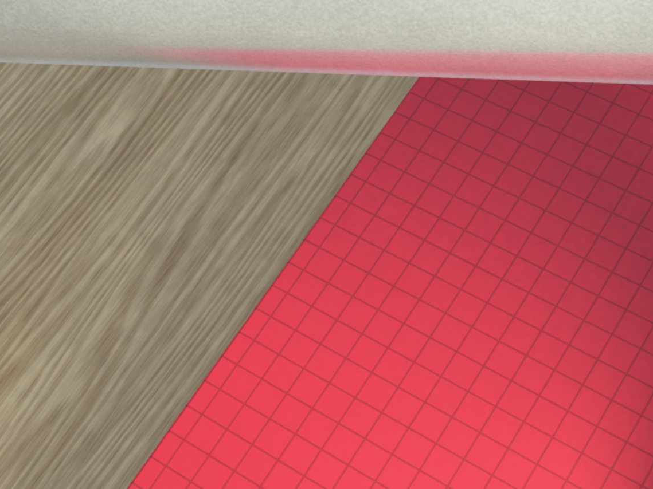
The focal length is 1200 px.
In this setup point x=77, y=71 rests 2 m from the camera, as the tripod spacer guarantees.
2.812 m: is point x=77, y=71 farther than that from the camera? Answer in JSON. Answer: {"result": false}
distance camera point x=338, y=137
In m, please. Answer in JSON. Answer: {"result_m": 1.875}
